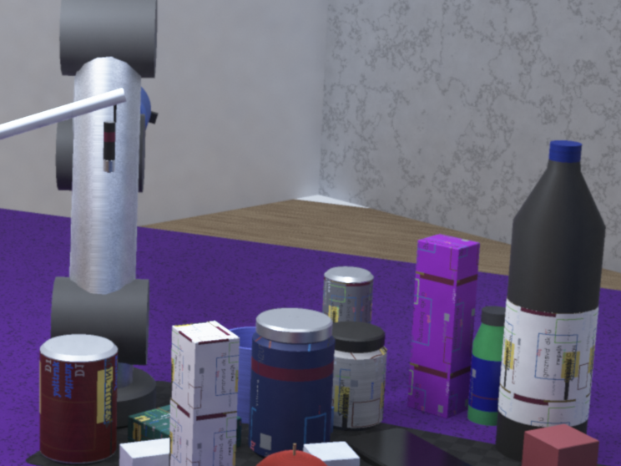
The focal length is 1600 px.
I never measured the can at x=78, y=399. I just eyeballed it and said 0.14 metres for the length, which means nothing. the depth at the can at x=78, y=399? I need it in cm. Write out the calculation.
Actual size ≈ 12.5 cm
Endpoints: (77, 465), (79, 334)
Size in the image = sqrt((79 - 77)^2 + (465 - 334)^2) = 131 px
Distance from the camera = focal length * actual size / size in the image = 1600 * 12.5 / 131 = 152.7 cm
